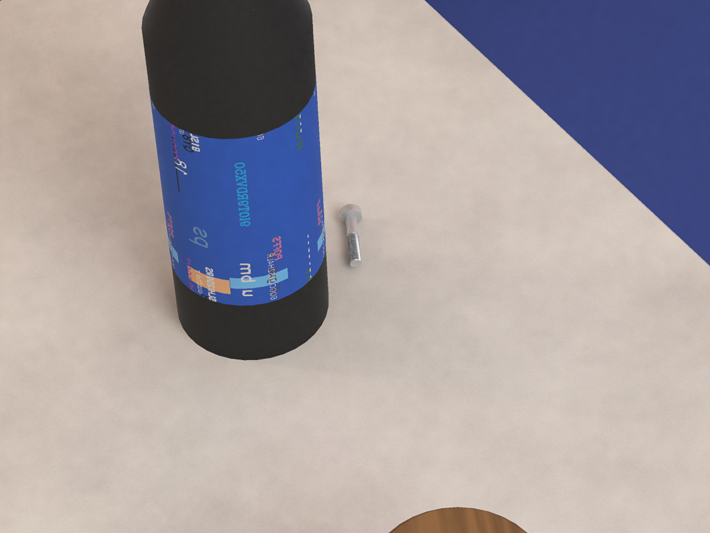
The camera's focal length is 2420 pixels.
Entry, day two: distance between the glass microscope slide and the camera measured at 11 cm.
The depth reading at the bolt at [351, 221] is 123 cm.
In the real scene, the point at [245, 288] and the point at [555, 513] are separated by 18 cm, point to point.
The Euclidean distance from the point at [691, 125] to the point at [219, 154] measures 146 cm.
